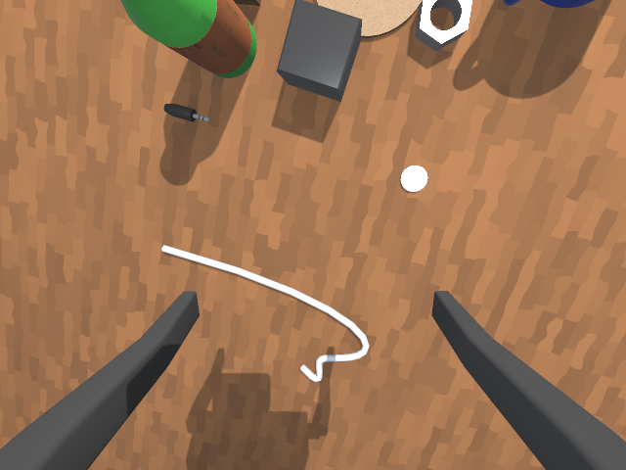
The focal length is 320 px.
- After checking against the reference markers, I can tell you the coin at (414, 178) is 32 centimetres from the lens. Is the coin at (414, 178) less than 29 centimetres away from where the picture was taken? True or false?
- False.
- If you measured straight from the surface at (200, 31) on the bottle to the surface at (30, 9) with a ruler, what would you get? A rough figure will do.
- 26 centimetres.
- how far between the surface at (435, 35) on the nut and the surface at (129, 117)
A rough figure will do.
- 31 centimetres.
